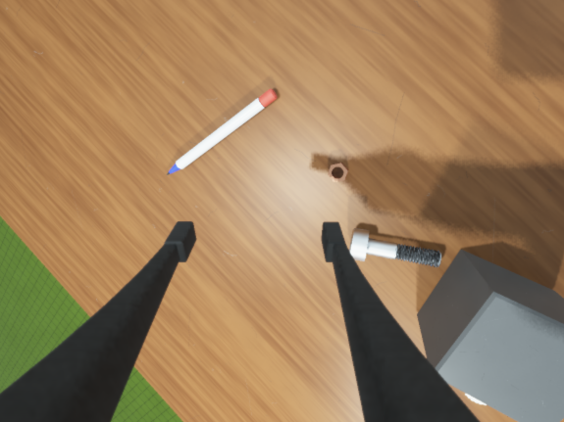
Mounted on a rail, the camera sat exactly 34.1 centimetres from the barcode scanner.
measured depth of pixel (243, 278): 25.2 centimetres
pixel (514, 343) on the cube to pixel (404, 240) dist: 8.2 centimetres
